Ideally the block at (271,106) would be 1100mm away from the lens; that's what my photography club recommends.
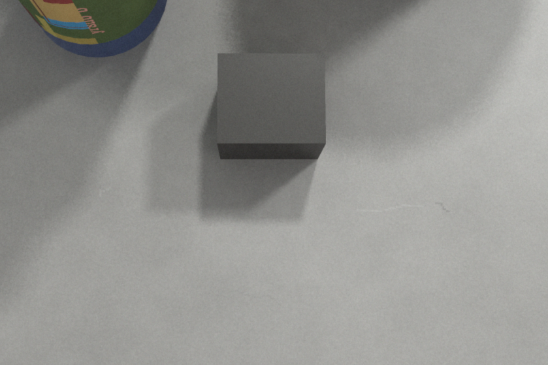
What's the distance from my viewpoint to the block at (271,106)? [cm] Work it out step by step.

Physical size ≈ 2.9 cm
Endpoints: (217, 106), (324, 106)
Size in pixels = 324 − 217 = 107 px
Focal length ≈ 870 px
Depth = focal length × physical size ÷ size in pixels = 870 × 2.9 ÷ 107 = 23.6 cm
